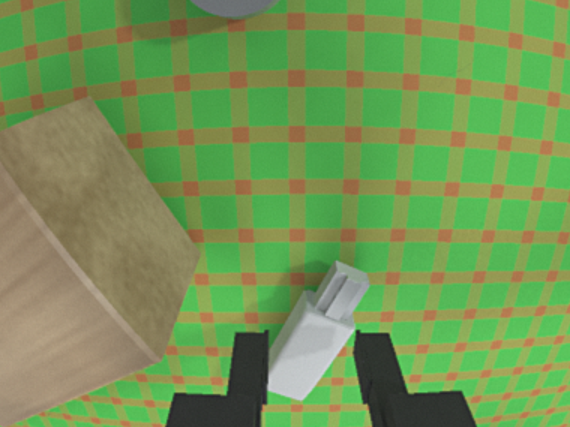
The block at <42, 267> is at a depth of 0.08m.
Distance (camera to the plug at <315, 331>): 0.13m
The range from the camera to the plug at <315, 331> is 0.13m.
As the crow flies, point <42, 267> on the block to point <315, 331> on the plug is 0.08m.
